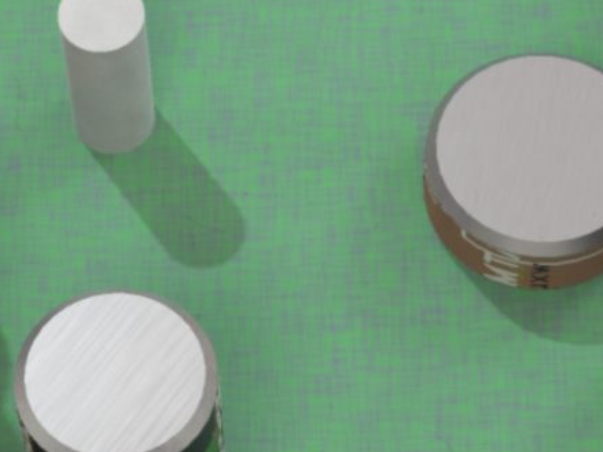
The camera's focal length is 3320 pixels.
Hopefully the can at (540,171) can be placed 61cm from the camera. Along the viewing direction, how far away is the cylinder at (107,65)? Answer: 118.3cm
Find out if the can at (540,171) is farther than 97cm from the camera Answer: Yes
